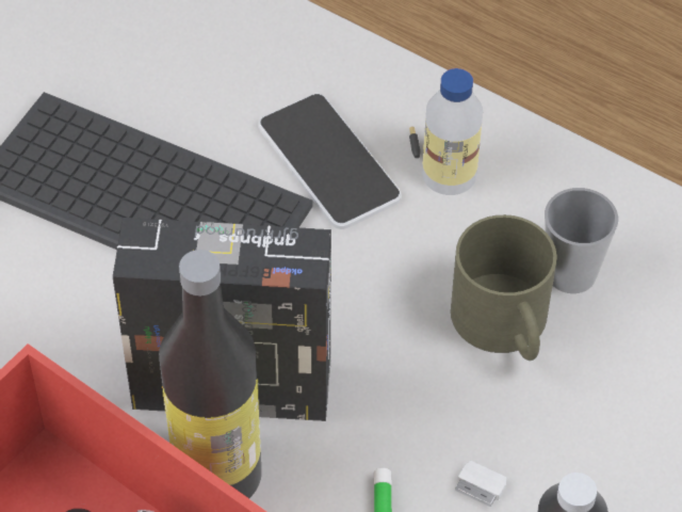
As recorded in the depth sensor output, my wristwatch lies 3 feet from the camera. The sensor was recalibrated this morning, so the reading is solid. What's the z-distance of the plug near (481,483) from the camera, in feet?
About 5.4 feet

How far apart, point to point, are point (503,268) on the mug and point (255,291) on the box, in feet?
About 1.1 feet

